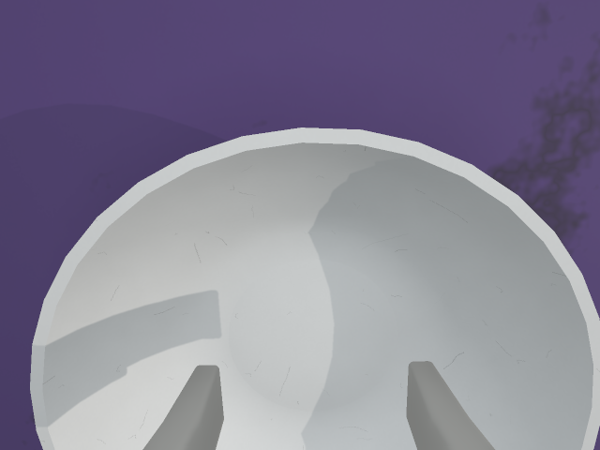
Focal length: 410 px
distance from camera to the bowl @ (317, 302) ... 13.4 cm.
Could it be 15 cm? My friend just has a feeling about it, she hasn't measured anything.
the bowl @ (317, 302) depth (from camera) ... 13.4 cm.
